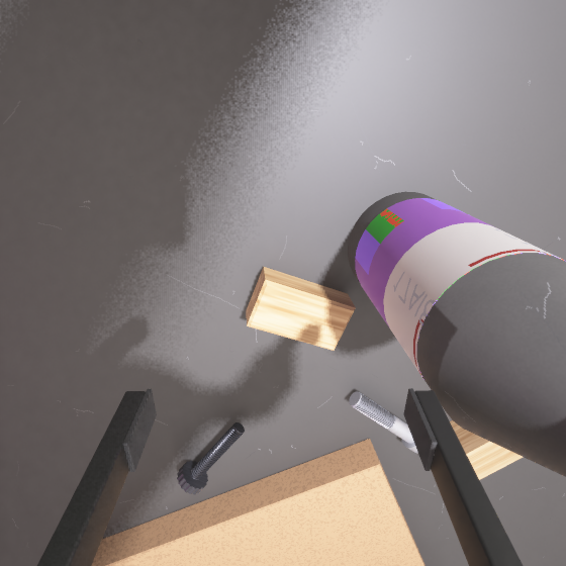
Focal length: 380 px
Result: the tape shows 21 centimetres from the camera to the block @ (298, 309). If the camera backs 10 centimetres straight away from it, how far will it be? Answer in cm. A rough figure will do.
That comes to 31 centimetres.
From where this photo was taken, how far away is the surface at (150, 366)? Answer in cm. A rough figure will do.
The depth is 24 centimetres.
